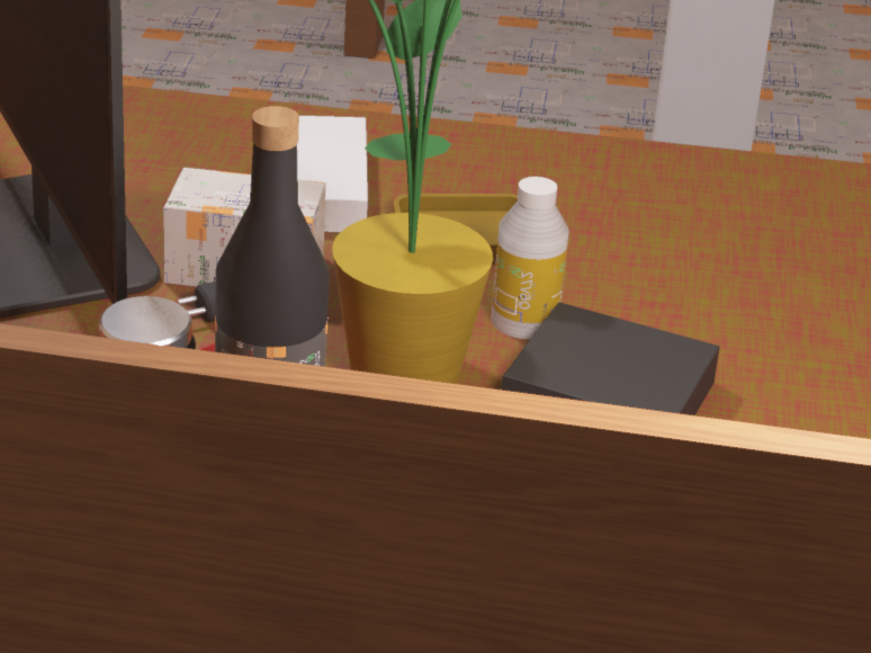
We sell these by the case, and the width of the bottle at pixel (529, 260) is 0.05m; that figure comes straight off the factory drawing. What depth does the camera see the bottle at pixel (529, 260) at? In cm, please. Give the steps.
True span ~ 5.0 cm, as given
Endpoints: (496, 254), (565, 261)
Apparent span = sqrt((565 - 496)**2 + (261 - 254)**2) = 69 px
Focal length ~ 1920 px
Distance from the camera = focal length * true span / apparent span = 1920 * 5.0 / 69 = 139.1 cm
